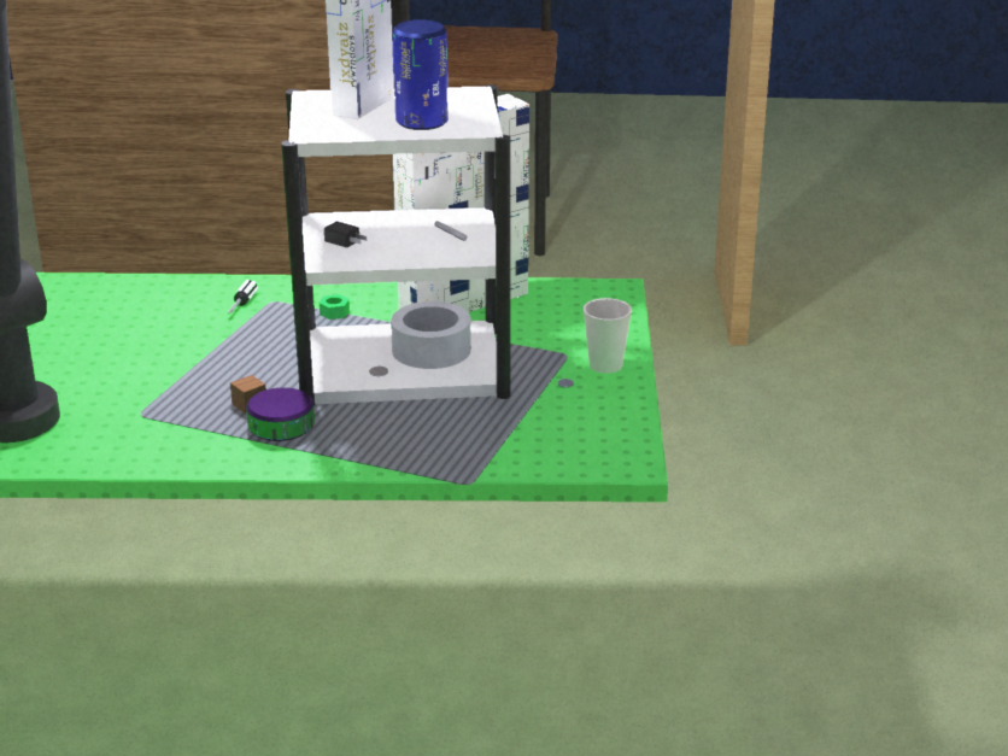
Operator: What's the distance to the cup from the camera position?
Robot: Depth: 2.21 m.
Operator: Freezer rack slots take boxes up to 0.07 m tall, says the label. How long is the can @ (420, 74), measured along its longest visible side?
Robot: Estimated 0.13 m.
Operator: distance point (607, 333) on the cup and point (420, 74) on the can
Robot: It comes to 0.45 m.
